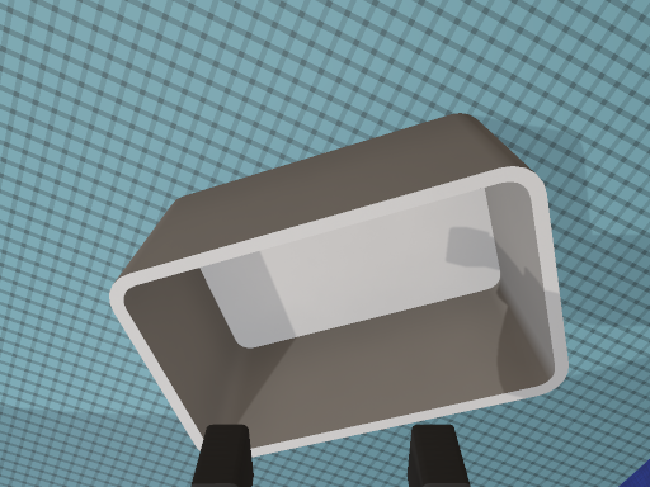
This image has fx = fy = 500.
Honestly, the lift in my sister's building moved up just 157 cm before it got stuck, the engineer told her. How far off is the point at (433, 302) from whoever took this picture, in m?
0.306 metres
